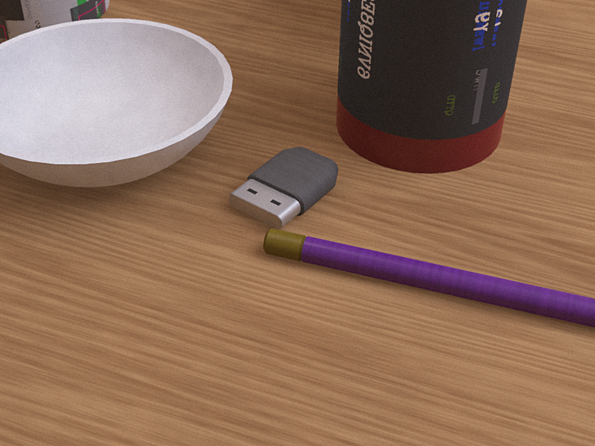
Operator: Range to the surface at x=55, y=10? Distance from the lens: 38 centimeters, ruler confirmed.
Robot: 38 centimeters, as you mentioned.
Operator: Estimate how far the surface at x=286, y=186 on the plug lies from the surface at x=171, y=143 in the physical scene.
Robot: I get 4.1 centimeters.
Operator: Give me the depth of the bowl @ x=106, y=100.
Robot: 35.2 centimeters.
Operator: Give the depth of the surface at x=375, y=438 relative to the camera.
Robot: The camera is 23.7 centimeters from the surface at x=375, y=438.
